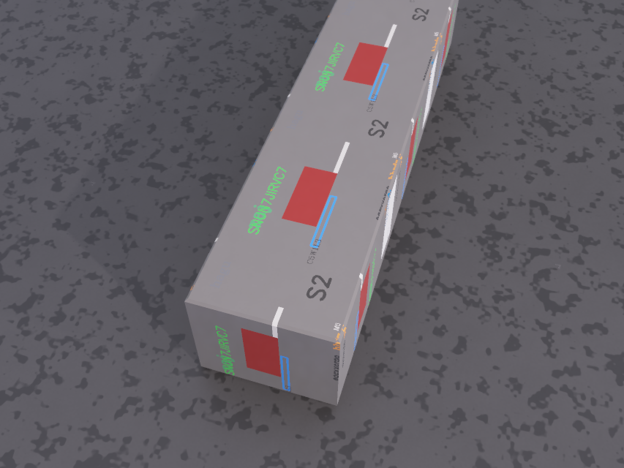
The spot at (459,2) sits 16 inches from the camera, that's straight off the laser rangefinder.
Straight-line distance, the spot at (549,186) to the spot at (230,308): 6.5 inches.
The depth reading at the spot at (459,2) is 16 inches.
